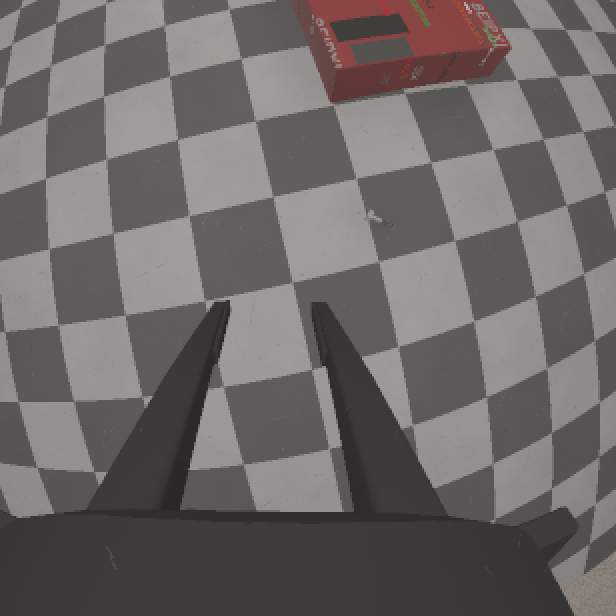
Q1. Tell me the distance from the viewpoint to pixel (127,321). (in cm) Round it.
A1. about 21cm

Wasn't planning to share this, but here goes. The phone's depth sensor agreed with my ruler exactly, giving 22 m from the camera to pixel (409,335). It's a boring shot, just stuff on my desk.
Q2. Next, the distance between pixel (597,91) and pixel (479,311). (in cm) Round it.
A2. about 24cm

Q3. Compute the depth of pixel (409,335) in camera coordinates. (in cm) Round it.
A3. That 22 m doesn't fit this picture. I'd estimate 22cm.

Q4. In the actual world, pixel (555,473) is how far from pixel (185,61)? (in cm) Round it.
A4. about 41cm

